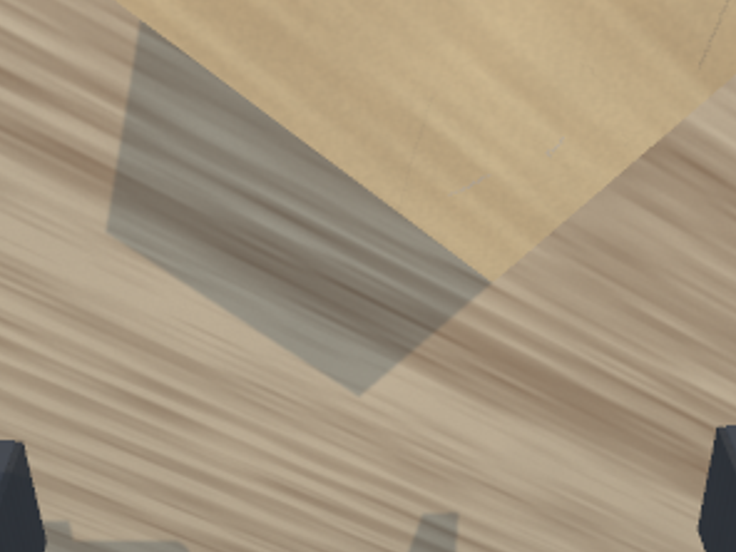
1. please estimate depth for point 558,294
Point 558,294 sits about 216 mm away.
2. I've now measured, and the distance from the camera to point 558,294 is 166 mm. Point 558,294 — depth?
166 mm from the camera.
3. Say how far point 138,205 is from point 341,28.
It comes to 70 mm.
